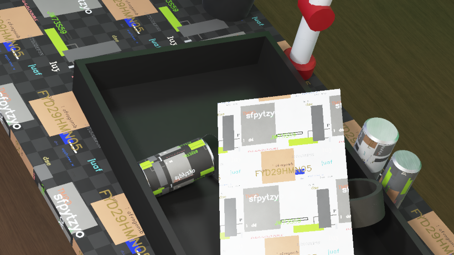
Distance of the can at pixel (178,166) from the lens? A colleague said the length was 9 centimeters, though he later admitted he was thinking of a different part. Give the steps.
Physical span ≈ 11.6 cm
Opposite edges: (146, 179), (211, 152)
Apparent span = √((211 − 146)² + (179 − 152)²) = 70 px
Focal length ≈ 790 px
Depth = focal length × physical span ÷ apparent span = 790 × 11.6 ÷ 70 = 130.9 cm
